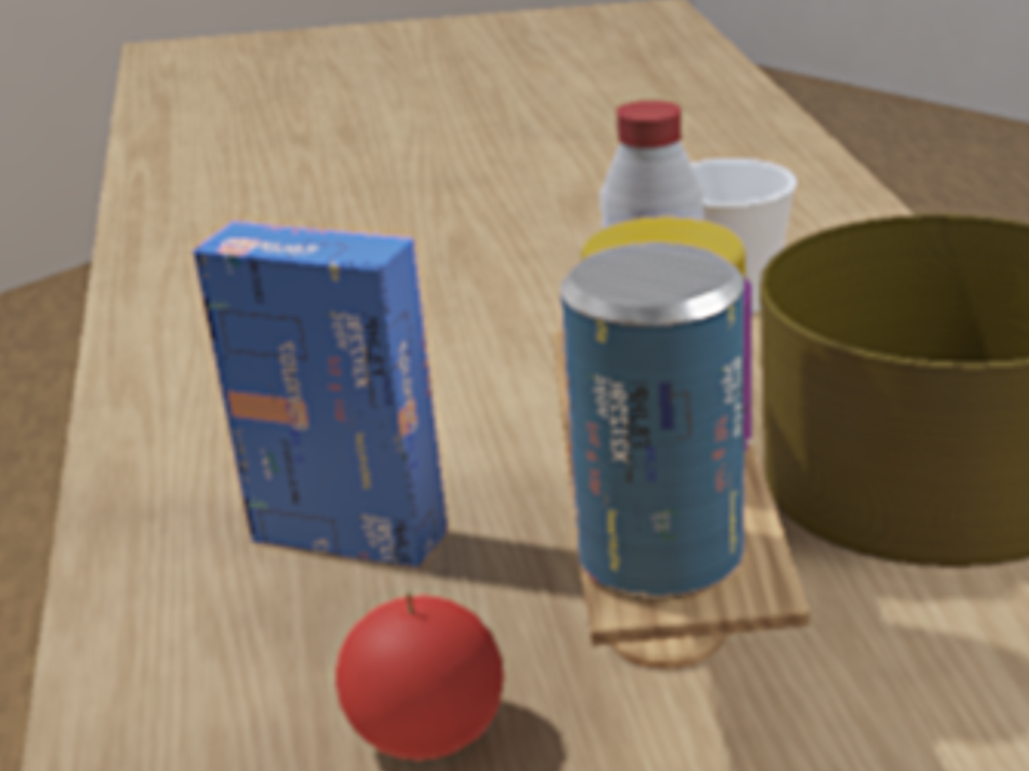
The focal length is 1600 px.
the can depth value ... 56.6 cm
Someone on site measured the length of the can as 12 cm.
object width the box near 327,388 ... 9.6 cm
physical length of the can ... 12 cm
